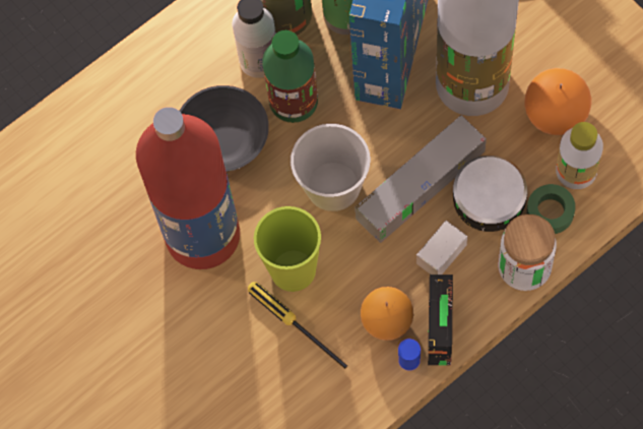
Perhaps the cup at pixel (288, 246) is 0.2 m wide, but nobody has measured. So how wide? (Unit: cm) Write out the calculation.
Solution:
Distance from the camera ~ 201.9 cm
Edge pixels: (256, 249), (318, 249)
Span in the image = 318 - 256 = 62 px
Focal length ~ 1790 px
Actual span = distance from the camera * span in the image / focal length = 201.9 * 62 / 1790 = 7.0 cm
